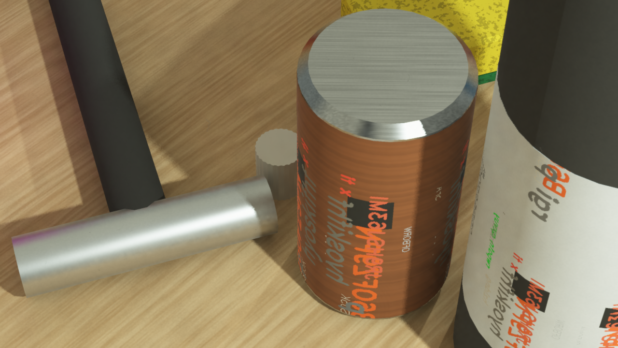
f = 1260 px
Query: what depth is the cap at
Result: It's roughly 21.8in from the lens.
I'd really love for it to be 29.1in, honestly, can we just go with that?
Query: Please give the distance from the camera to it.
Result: Roughly 21.8in from the viewpoint.
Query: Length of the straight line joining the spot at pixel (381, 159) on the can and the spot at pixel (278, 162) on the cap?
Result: approx 4.5in
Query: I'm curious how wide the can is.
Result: It's about 2.5in across.
